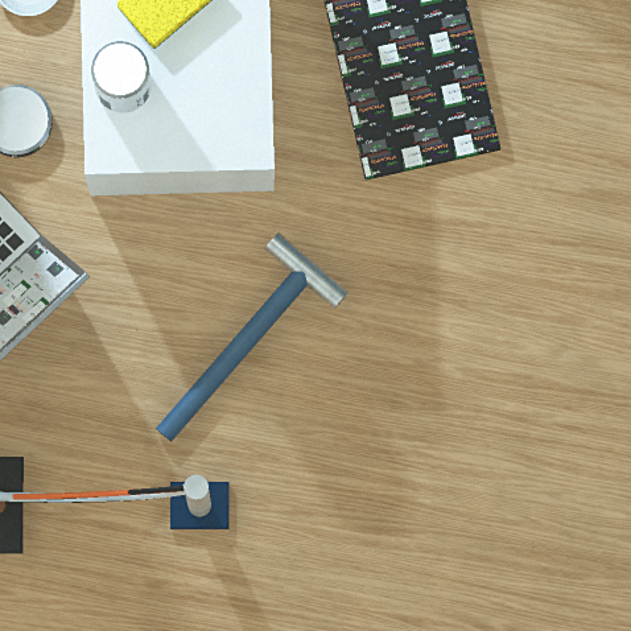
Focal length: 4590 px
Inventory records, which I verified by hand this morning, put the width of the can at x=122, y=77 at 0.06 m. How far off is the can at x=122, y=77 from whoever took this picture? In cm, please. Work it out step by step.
Real size = 6.0 cm (from the question)
Endpoints: (93, 76), (149, 76)
Size in the image = 149 − 93 = 56 px
Depth = focal length × real size ÷ size in the image = 4590 × 6.0 ÷ 56 = 491.8 cm
